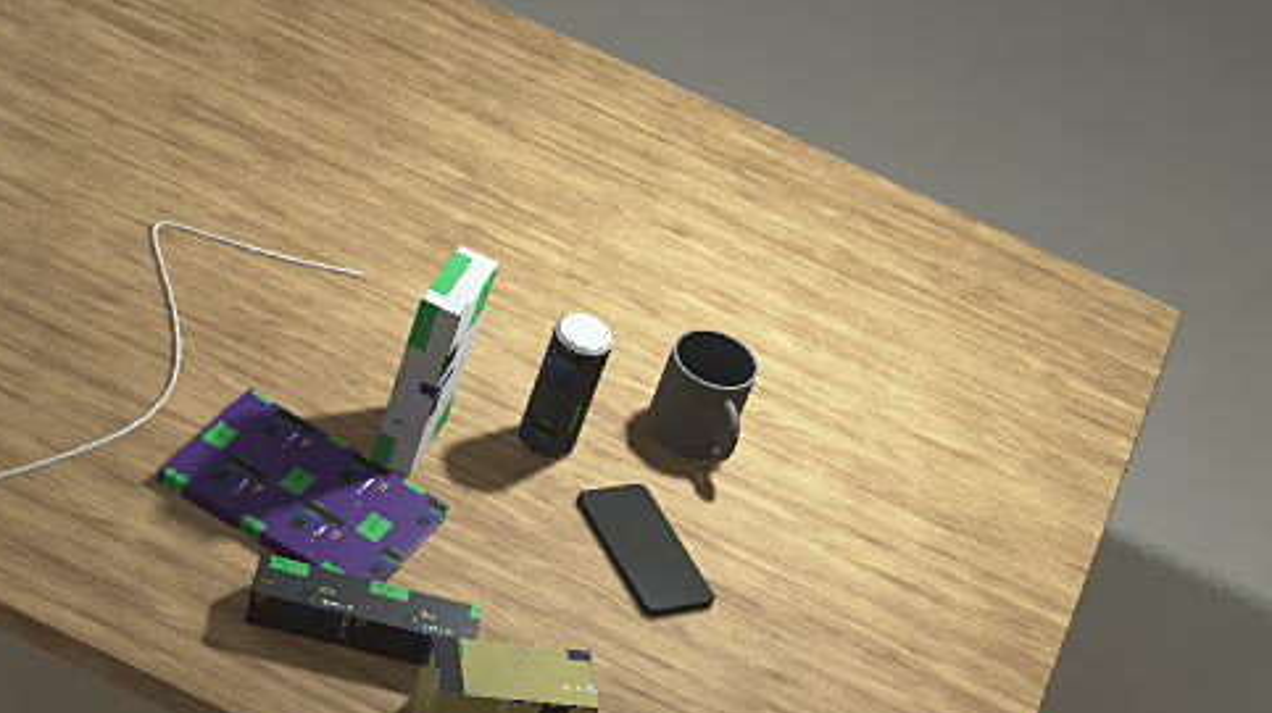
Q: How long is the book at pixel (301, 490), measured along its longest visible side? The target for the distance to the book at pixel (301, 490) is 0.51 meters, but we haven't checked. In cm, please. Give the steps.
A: Distance ≈ 253.9 cm
Edges: (200, 433), (408, 556)
Size in the image = √((408 - 200)² + (556 - 433)²) = 242 px
Focal length ≈ 2970 px
Actual size = distance · size in the image / focal length = 253.9 · 242 / 2970 = 20.7 cm
